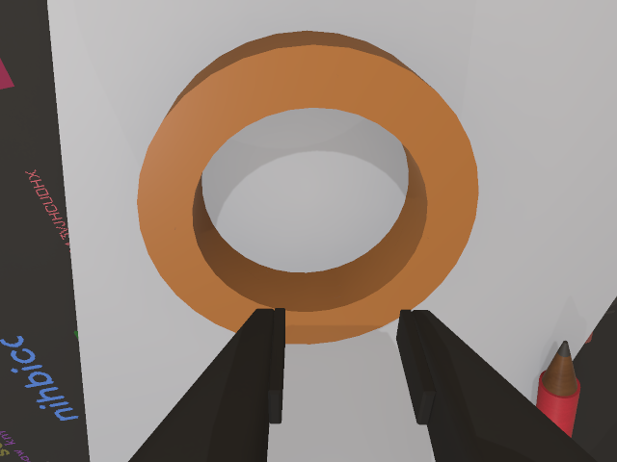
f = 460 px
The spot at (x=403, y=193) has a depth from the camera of 173 millimetres.
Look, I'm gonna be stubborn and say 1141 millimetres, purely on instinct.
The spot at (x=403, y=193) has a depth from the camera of 173 millimetres.
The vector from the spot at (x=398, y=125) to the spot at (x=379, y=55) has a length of 21 millimetres.
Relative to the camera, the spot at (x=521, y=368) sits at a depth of 231 millimetres.
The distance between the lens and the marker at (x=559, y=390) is 218 millimetres.
